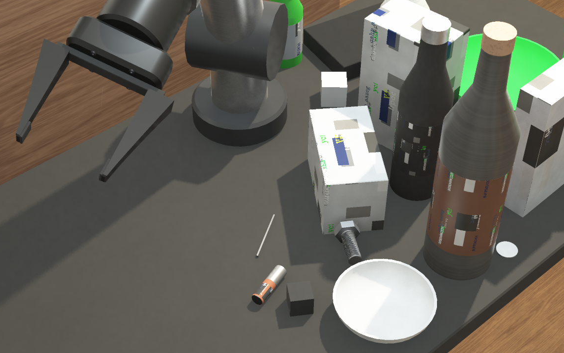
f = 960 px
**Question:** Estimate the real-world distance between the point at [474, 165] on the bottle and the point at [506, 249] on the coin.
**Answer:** About 18.5 centimetres.

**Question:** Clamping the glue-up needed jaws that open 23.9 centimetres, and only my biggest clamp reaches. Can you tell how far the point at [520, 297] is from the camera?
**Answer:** About 204.4 centimetres.

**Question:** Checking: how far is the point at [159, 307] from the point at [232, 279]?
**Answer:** About 8.5 centimetres.

